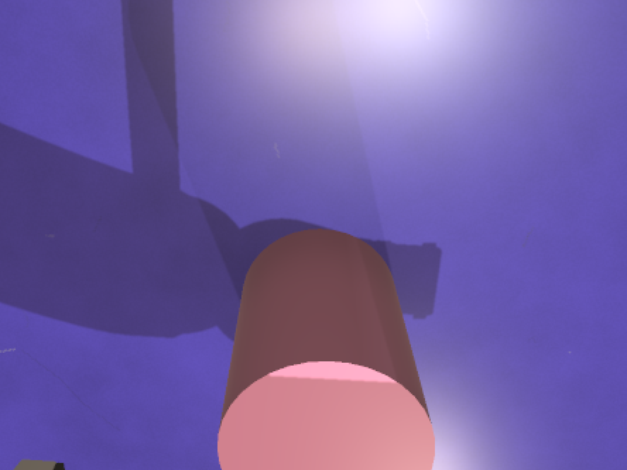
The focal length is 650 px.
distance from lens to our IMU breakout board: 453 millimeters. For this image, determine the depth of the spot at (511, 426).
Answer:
268 millimeters
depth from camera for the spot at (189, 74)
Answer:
206 millimeters
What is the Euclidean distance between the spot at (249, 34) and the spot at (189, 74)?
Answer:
23 millimeters
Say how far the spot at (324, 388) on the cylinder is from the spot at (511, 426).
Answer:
134 millimeters
